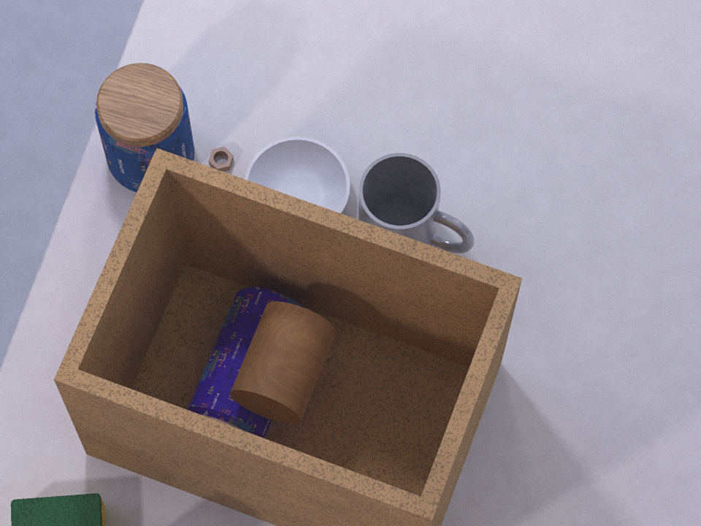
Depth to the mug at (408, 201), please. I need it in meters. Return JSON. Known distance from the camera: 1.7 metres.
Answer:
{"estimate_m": 1.7}
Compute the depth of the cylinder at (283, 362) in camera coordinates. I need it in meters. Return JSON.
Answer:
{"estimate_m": 1.5}
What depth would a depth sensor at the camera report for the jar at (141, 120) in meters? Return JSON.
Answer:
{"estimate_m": 1.6}
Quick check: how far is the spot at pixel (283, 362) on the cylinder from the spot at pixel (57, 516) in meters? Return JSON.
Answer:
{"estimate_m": 0.2}
